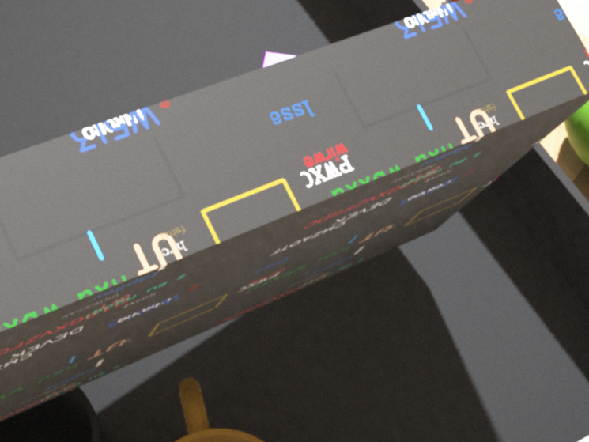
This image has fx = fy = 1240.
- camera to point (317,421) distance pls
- approximately 63.1 centimetres
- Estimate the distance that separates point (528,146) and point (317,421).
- approximately 18.7 centimetres
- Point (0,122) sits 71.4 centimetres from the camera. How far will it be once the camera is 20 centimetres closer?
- 51.4 centimetres
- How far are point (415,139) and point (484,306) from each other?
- approximately 22.5 centimetres
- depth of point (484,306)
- approximately 65.9 centimetres
